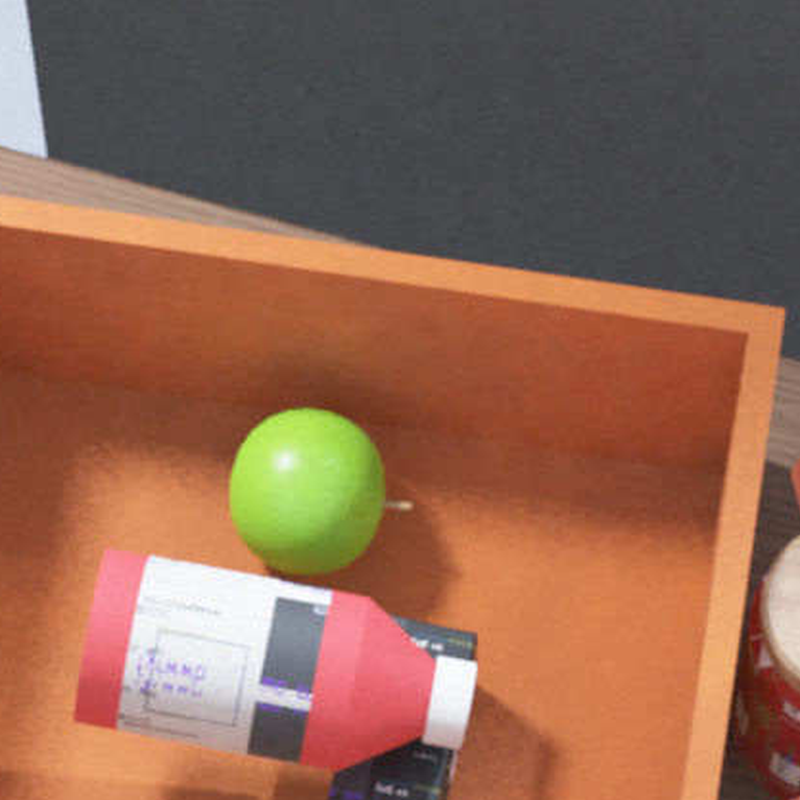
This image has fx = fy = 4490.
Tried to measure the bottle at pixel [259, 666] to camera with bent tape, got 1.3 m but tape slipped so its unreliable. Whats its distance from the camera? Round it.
1.5 m
